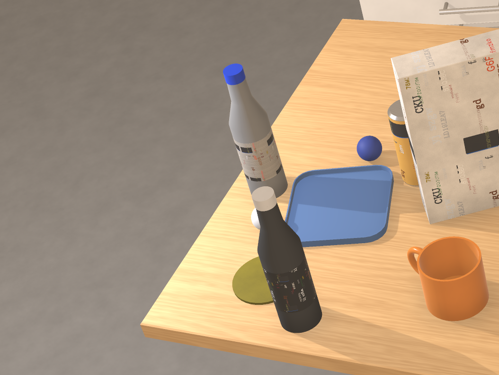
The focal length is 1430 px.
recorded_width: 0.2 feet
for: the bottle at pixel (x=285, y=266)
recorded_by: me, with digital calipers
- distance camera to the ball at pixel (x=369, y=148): 7.4 feet
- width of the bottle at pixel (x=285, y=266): 0.2 feet
